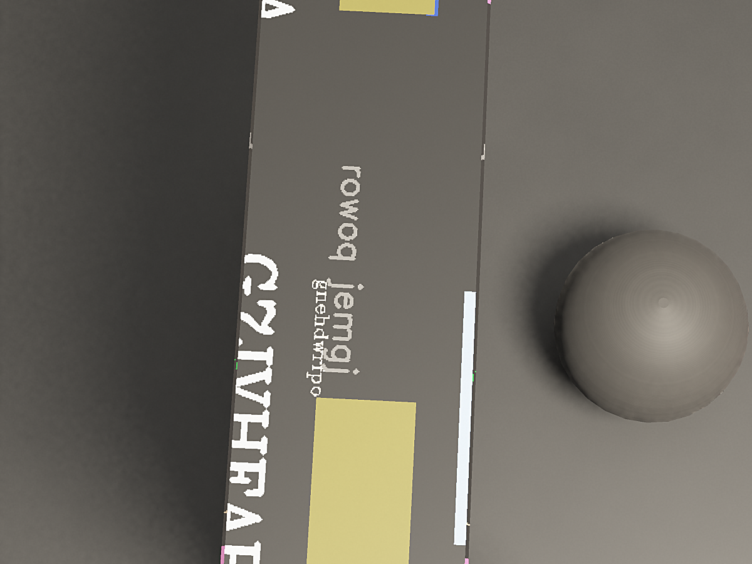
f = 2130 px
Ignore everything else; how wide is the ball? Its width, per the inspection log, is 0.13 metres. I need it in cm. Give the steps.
Actual size = 13.0 cm (given)
So the width is 13.0 cm.
